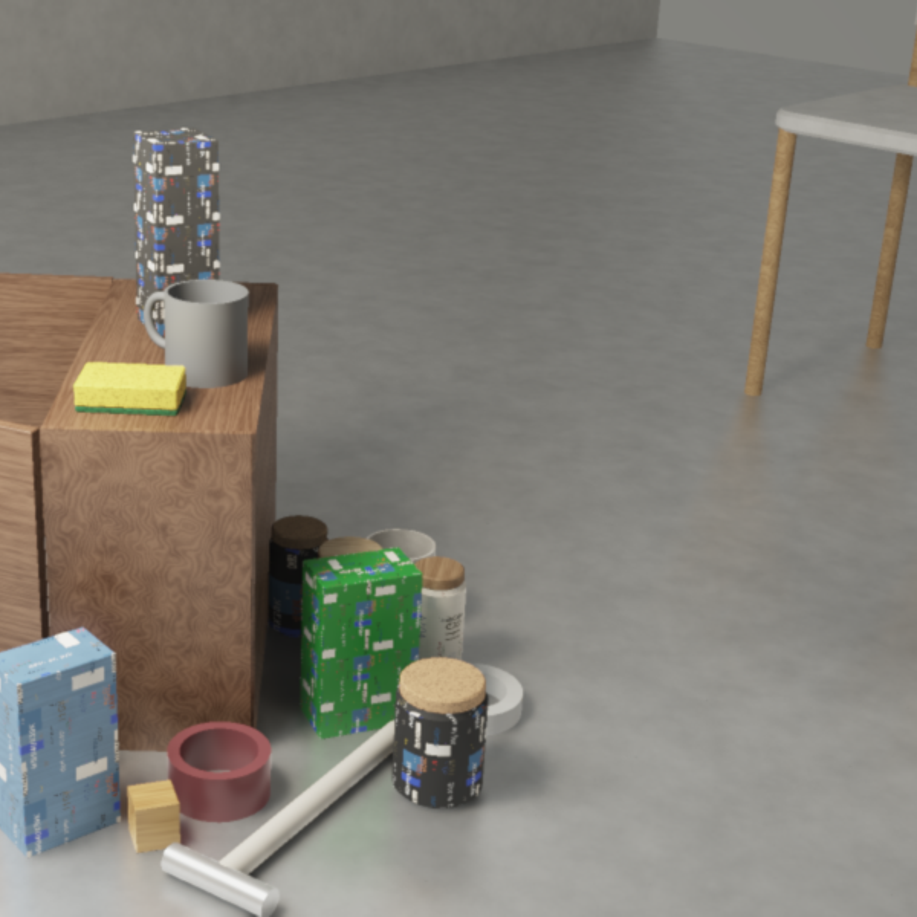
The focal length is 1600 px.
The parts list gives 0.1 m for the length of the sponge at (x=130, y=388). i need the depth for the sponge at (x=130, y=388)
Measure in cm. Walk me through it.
Physical size = 10.0 cm (as stated)
Opposite edges: (75, 387), (185, 391)
Size in pixels = sqrt((185 - 75)^2 + (391 - 387)^2) = 110 px
Distance = focal length * physical size / size in pixels = 1600 * 10.0 / 110 = 145.5 cm
